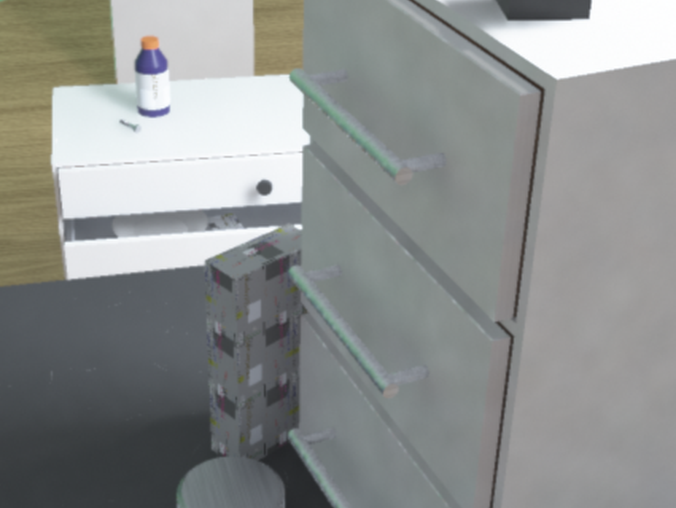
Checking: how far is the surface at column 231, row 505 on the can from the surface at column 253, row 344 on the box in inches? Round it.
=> 5
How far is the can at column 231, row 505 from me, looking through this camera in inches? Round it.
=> 37
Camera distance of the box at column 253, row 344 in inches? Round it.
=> 38
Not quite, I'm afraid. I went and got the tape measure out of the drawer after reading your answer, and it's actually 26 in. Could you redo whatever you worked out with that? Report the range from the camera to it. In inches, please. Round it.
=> 26
